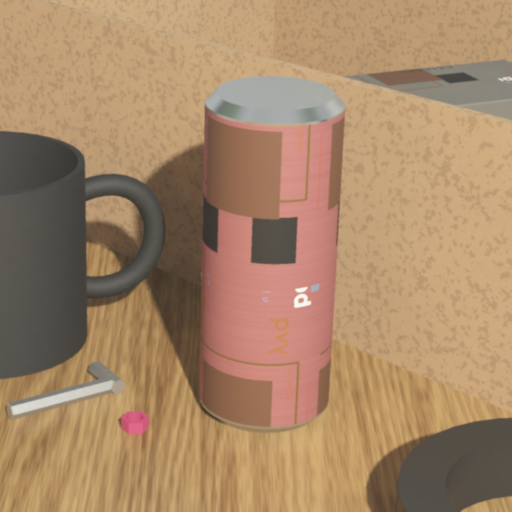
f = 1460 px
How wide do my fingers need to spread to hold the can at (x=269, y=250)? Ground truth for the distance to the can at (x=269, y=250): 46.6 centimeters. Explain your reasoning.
Depth = 46.6 cm (from the question)
Endpoints: (202, 252), (336, 256)
Size in the image = √((336 − 202)² + (256 − 252)²) = 134 px
Actual size = depth × size in the image ÷ focal length = 46.6 × 134 ÷ 1460 = 4.3 cm
